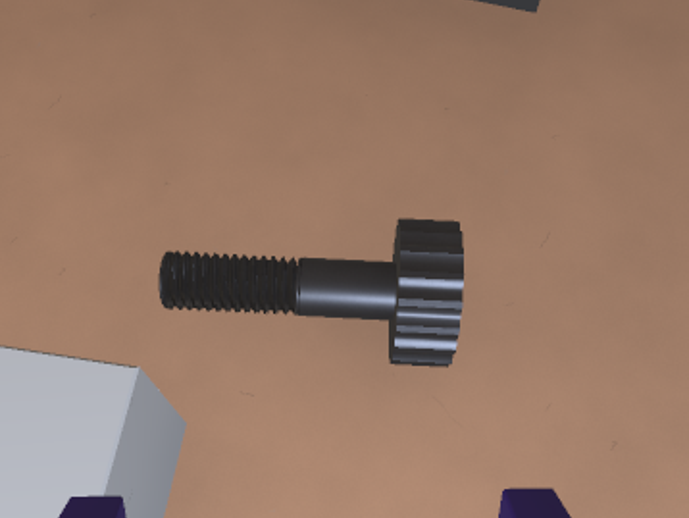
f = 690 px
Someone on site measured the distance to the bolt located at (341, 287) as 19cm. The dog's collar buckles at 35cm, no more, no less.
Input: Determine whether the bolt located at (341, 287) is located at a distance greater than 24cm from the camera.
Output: nope
